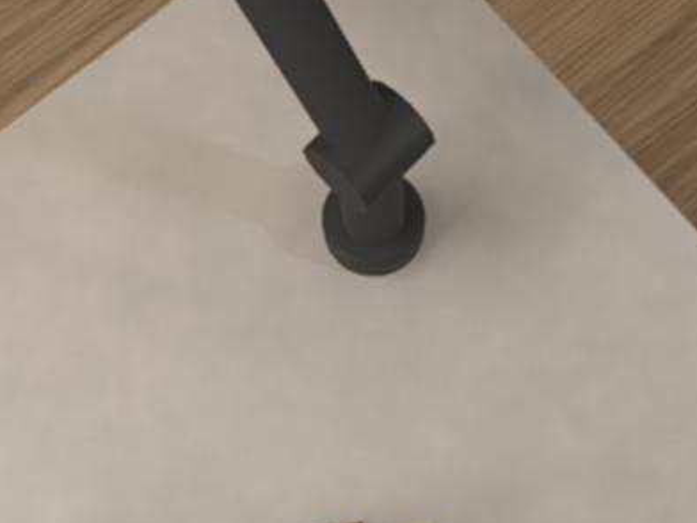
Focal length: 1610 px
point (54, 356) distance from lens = 1253 mm
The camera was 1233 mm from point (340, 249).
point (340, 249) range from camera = 1233 mm
